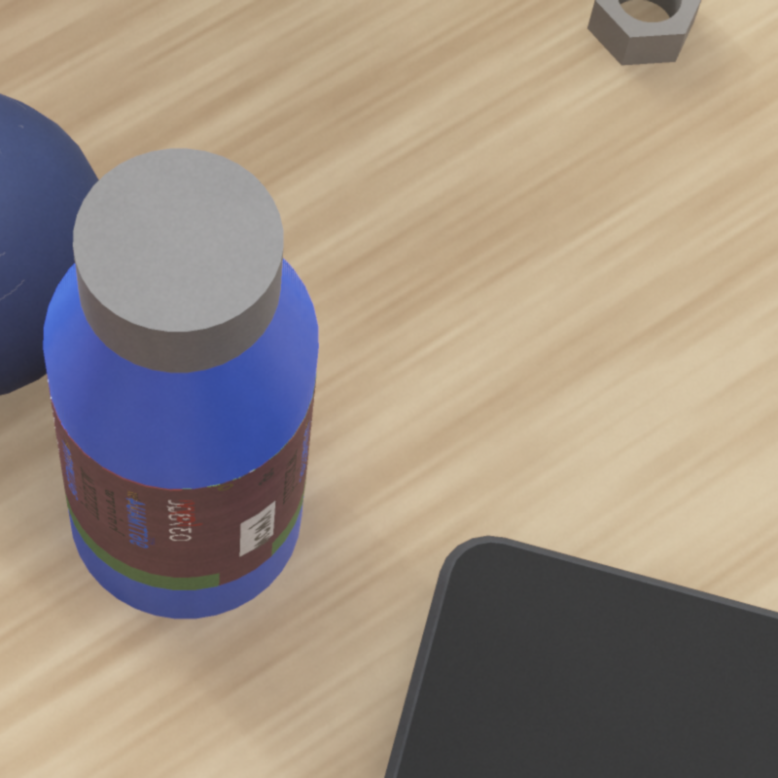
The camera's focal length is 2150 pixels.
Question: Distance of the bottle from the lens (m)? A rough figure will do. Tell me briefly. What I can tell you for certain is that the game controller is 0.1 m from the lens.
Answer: 0.31 m or so.

